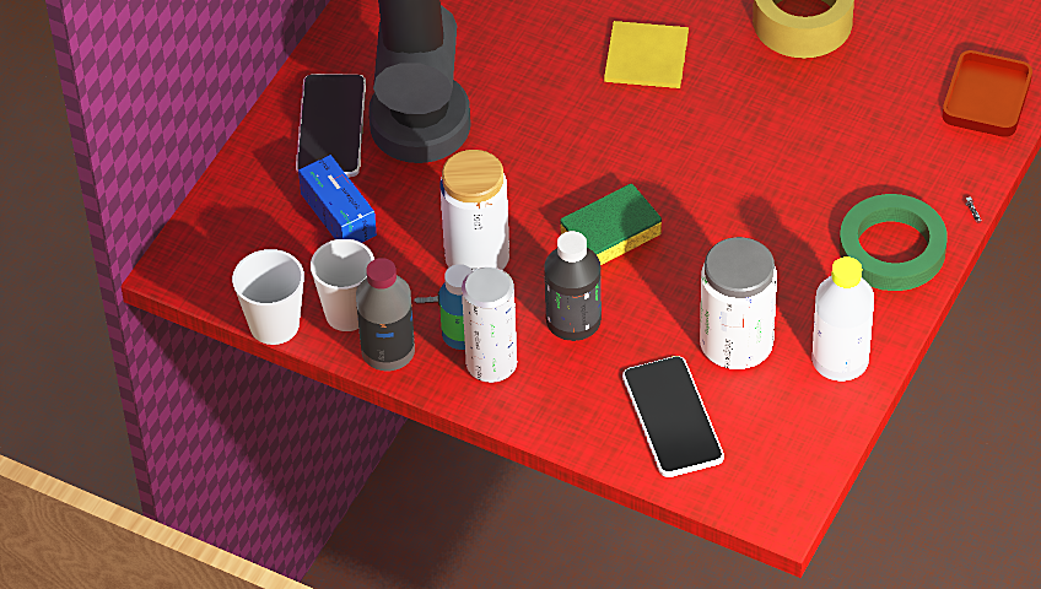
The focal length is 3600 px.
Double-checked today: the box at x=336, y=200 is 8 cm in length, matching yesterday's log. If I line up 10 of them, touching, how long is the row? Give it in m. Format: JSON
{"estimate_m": 0.8}
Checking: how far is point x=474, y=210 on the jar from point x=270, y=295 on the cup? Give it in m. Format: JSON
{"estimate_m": 0.19}
